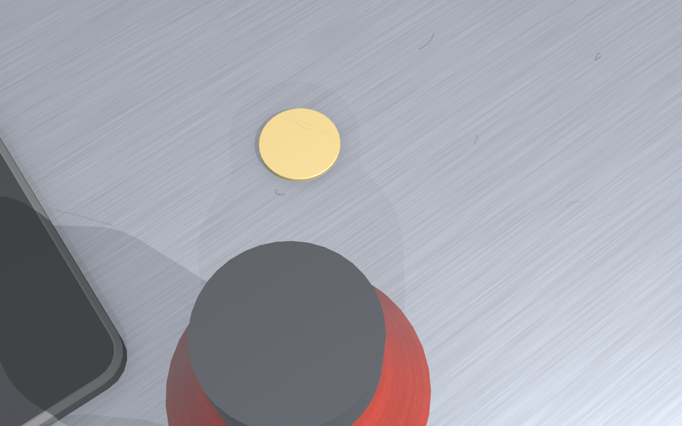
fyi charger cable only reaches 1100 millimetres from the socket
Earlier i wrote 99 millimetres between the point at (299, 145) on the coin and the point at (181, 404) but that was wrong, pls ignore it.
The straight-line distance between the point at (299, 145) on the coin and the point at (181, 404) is 129 millimetres.
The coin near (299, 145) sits 270 millimetres from the camera.
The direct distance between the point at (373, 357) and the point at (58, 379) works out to 131 millimetres.
